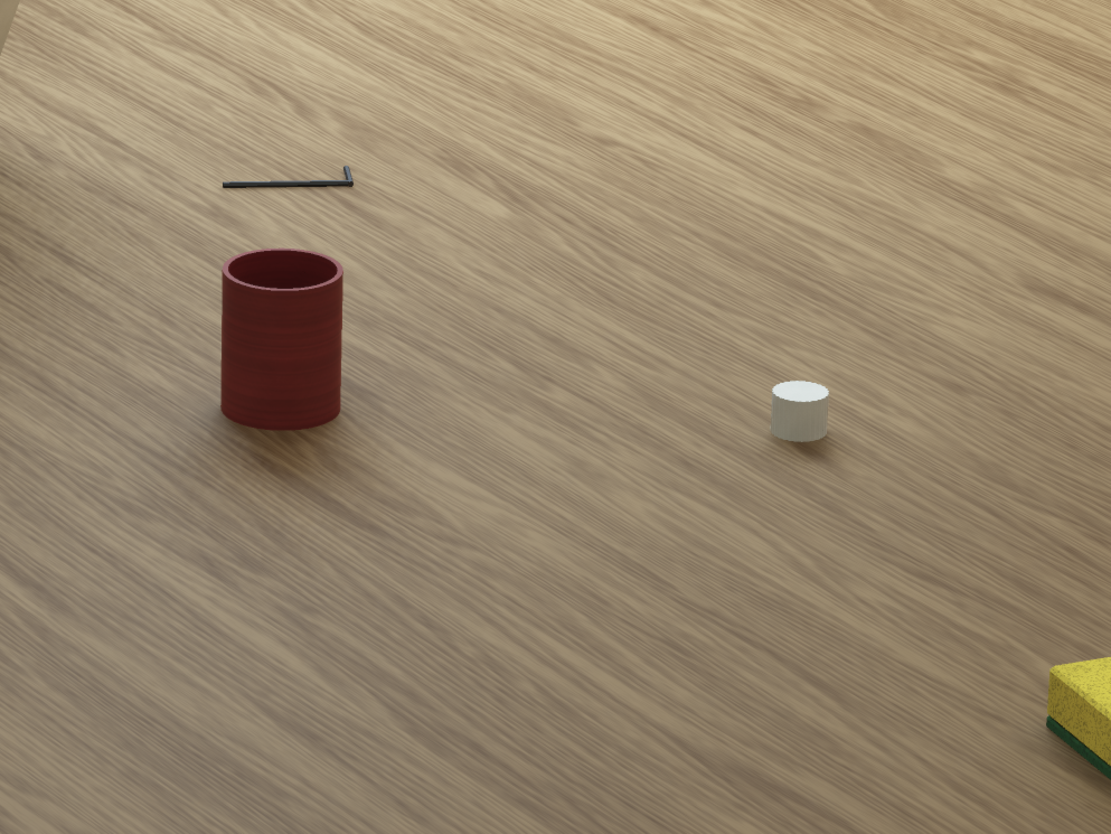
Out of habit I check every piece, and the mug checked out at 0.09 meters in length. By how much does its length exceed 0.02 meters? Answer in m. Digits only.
0.07
